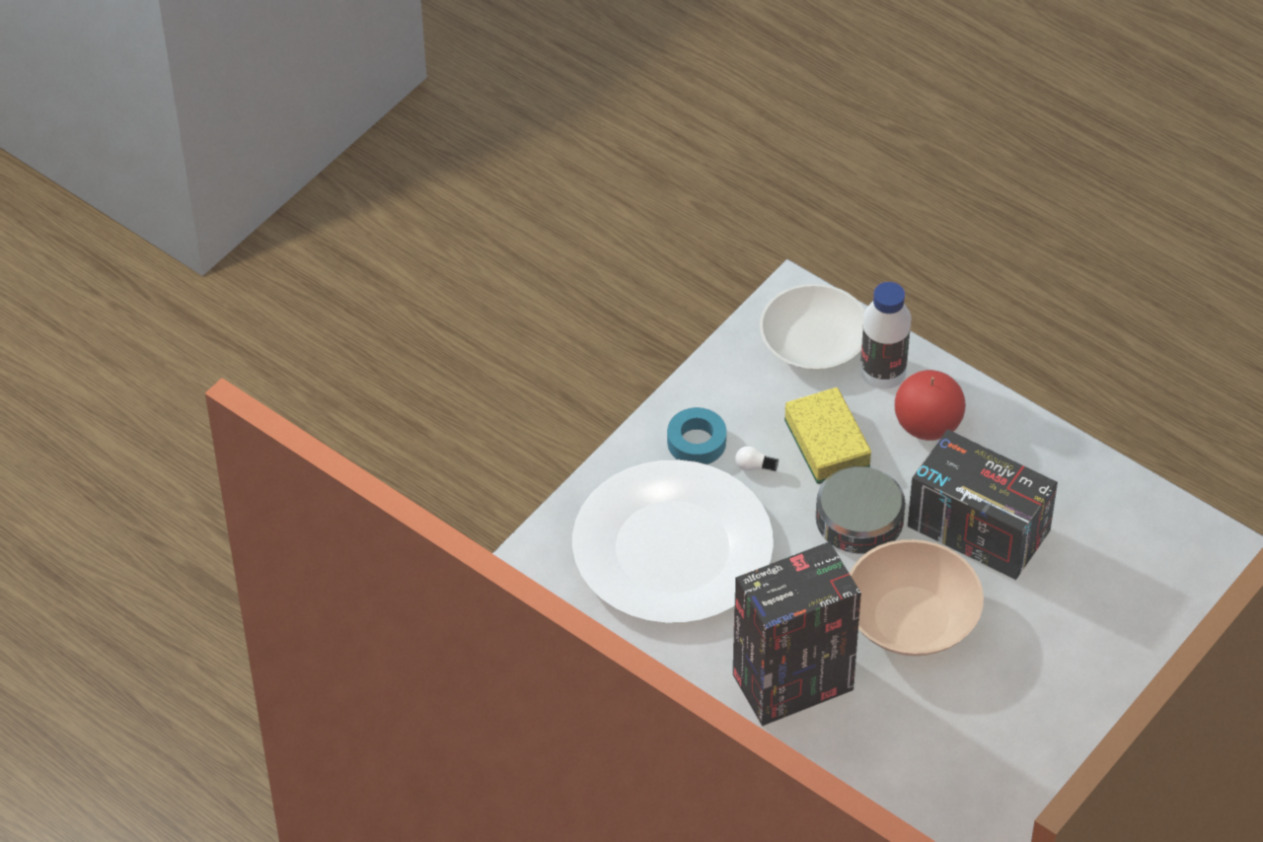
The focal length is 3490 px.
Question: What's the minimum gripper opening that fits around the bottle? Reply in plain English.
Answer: Something like 0.05 m.

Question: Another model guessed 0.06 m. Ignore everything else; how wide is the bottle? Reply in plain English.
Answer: Around 0.05 m across.

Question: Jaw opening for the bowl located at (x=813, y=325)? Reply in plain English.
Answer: Around 0.1 m, I'd say.

